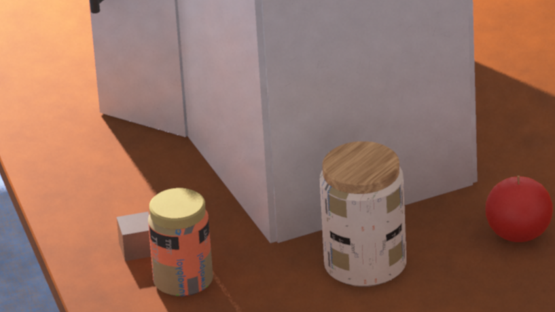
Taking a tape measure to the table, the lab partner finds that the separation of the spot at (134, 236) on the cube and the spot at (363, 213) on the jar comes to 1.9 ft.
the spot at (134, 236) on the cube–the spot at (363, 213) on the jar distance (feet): 1.9
